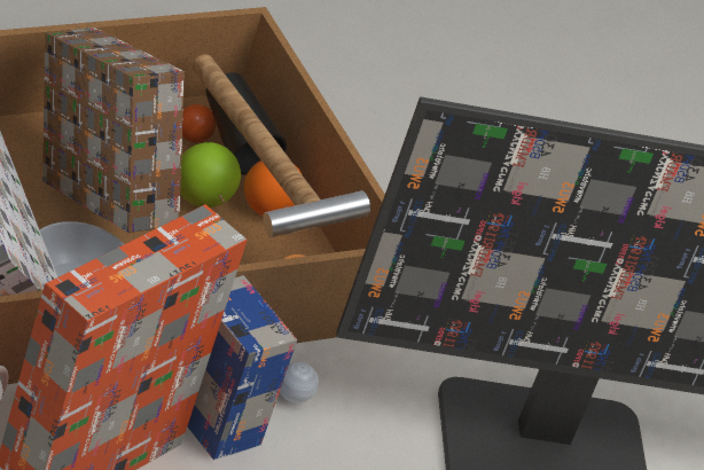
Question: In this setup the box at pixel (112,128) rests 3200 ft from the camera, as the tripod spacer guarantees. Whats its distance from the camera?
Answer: 3200 ft can't be right. It looks like about 11 ft.

